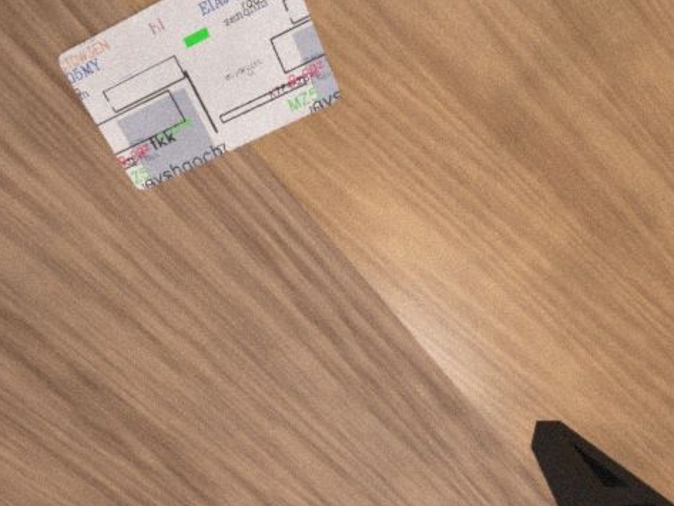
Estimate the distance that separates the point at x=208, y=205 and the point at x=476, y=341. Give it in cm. Around 13.6 cm, point to point.
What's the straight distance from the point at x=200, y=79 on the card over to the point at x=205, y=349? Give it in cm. About 11.9 cm apart.
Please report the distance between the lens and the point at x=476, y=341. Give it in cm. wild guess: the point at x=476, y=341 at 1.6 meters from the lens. Roughly 23.3 cm from the viewpoint.
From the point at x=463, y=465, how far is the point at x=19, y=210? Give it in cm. My estimate is 24.8 cm.
